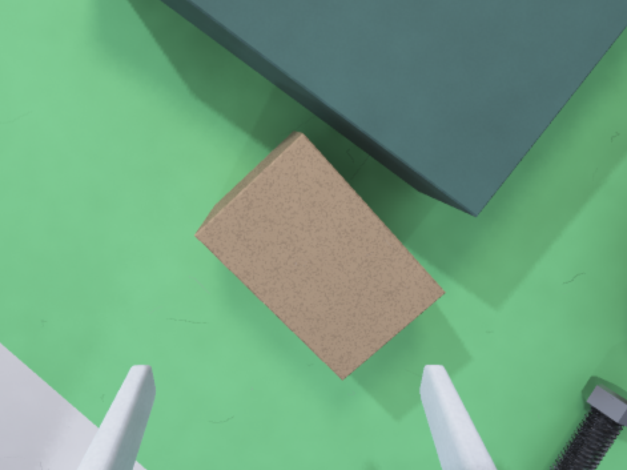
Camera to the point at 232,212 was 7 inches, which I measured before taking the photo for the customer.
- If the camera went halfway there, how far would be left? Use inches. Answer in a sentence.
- It works out to 3.5 inches.
